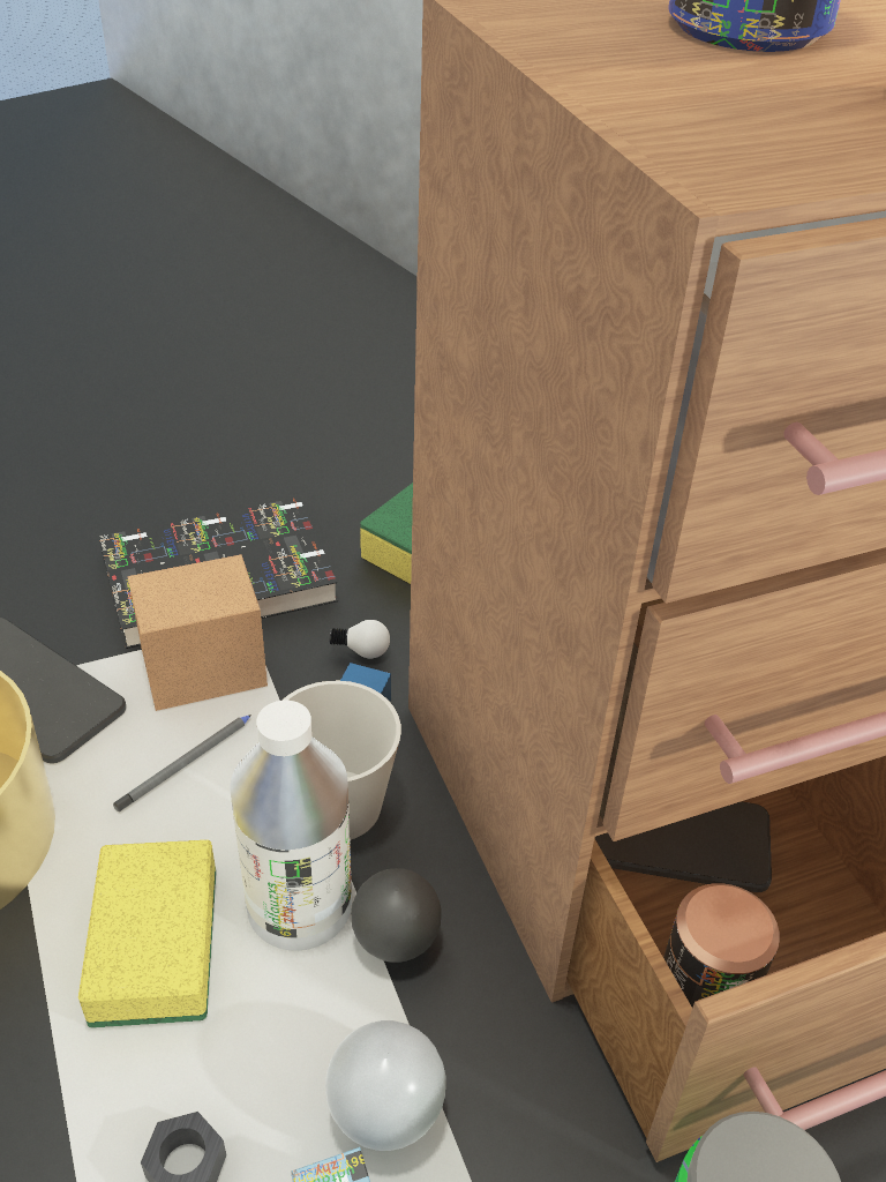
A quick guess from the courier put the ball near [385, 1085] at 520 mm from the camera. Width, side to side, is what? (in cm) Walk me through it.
Distance from the camera ≈ 63.8 cm
Edges: (325, 1085), (444, 1085)
Size in the image = 444 - 325 = 119 px
Focal length ≈ 1180 px
Actual size = distance from the camera * size in the image / focal length = 63.8 * 119 / 1180 = 6.4 cm
